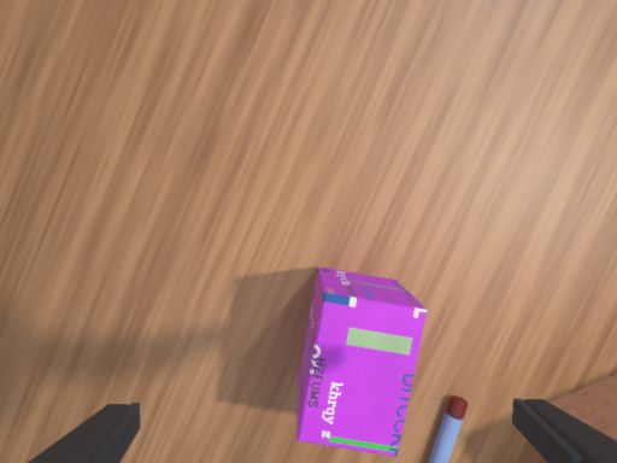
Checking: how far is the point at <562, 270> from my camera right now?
Approx. 25.2 cm.
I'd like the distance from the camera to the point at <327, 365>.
Approx. 19 cm.
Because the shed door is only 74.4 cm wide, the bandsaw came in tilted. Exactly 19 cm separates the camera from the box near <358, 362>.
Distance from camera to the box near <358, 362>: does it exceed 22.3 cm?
No.
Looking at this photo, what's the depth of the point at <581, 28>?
Approx. 24 cm.
